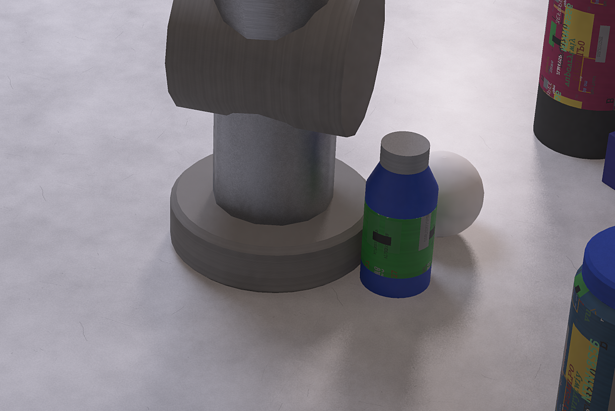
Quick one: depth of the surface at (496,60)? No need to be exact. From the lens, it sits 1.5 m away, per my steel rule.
1.5 m
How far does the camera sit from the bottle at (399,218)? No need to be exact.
1.16 m
